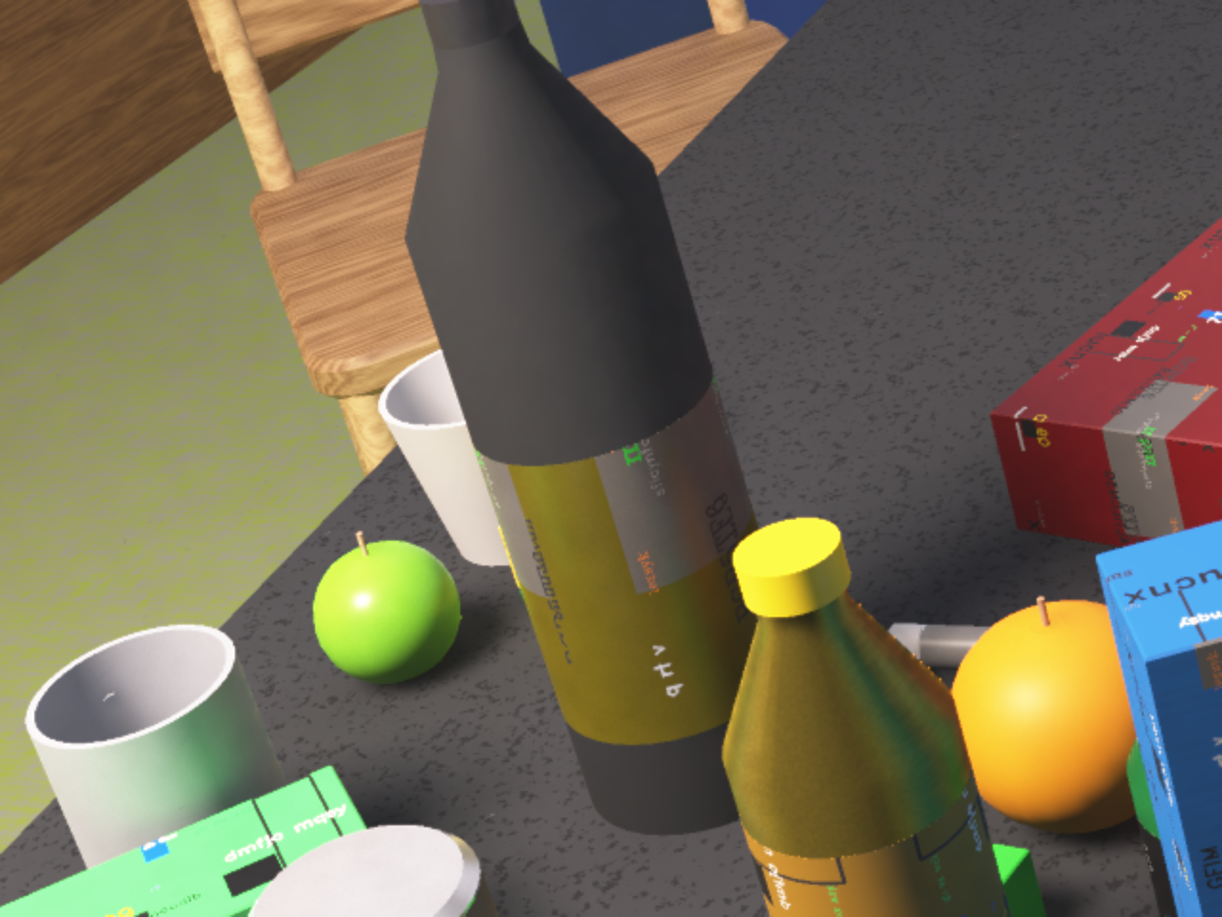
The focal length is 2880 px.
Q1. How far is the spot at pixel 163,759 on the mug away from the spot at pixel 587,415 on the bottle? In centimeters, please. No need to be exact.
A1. 19 cm

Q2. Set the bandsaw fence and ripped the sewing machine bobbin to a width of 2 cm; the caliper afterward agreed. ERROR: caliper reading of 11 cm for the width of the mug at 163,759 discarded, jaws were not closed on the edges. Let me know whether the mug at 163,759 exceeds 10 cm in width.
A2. no

